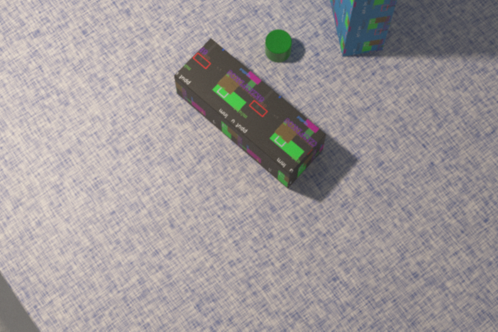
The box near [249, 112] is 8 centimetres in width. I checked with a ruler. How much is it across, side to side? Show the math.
Physical span = 8.0 cm, as given
No estimate is needed, so the answer is 8.0 cm.
